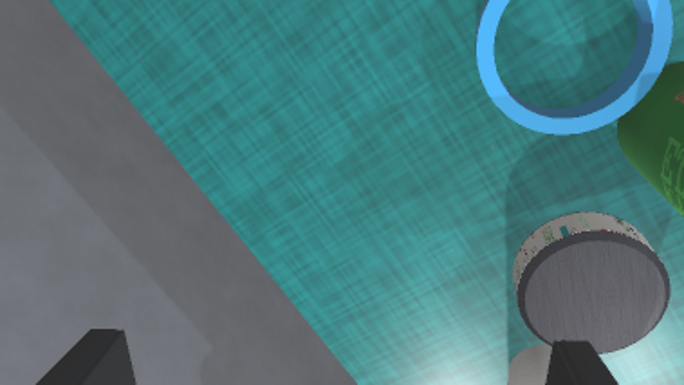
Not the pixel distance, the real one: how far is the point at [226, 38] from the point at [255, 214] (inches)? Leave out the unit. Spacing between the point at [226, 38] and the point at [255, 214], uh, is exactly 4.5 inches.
4.5
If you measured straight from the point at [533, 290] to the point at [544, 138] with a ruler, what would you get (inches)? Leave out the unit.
3.5
